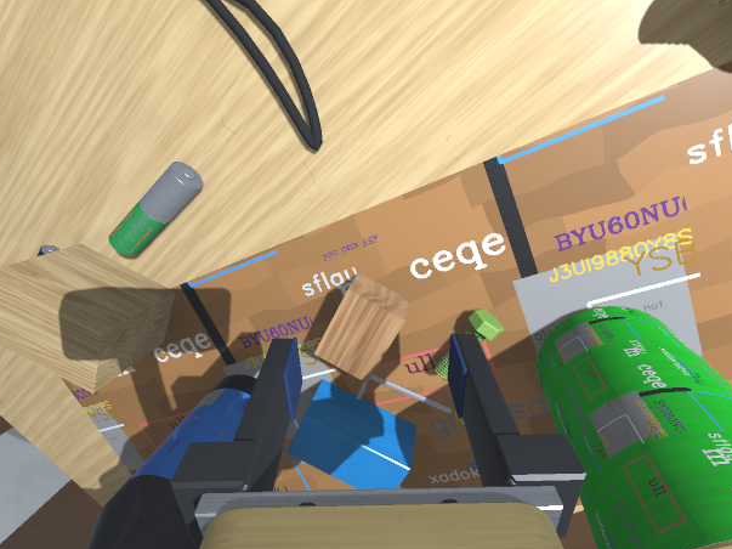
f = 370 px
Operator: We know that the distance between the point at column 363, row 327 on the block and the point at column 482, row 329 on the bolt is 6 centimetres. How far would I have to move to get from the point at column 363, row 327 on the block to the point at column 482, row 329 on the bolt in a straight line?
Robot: 6 centimetres
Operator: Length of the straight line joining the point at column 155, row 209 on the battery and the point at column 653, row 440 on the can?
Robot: Around 23.4 centimetres
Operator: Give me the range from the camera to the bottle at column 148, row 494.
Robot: Around 17.1 centimetres
